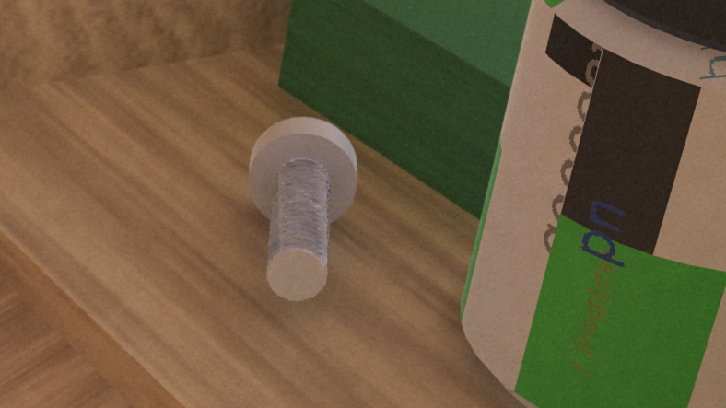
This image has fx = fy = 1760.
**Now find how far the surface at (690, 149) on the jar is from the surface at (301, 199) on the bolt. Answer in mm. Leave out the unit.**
91

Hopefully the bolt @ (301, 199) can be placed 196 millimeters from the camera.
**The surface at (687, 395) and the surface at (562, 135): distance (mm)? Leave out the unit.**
51

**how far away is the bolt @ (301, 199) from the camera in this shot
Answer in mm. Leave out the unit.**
350

